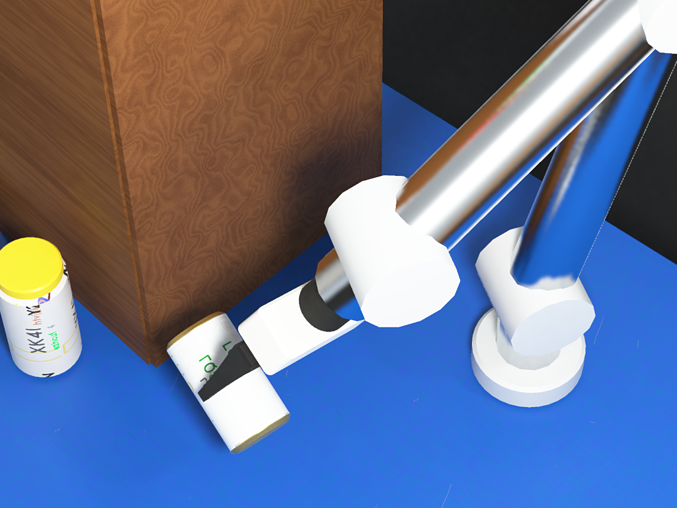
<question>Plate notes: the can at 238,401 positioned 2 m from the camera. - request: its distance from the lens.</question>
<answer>It's 2 m.</answer>
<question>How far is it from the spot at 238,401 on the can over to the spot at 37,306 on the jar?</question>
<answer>Straight line: 0.24 m.</answer>
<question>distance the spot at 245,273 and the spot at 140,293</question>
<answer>0.16 m</answer>
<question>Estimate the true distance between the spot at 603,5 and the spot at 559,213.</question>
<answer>0.27 m</answer>
